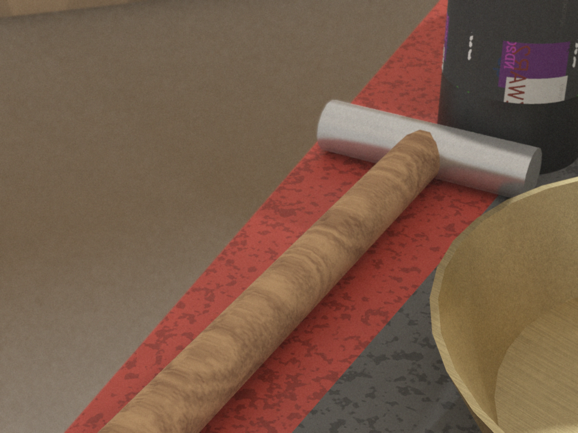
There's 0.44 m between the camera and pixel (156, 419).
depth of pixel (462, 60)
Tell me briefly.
The distance from the camera to pixel (462, 60) is 0.66 m.
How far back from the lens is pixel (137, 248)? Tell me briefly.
Pixel (137, 248) is at a depth of 2.64 m.
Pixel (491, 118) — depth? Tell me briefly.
Along the camera's viewing axis, pixel (491, 118) is 0.66 m out.
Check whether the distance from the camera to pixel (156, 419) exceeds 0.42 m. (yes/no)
Yes
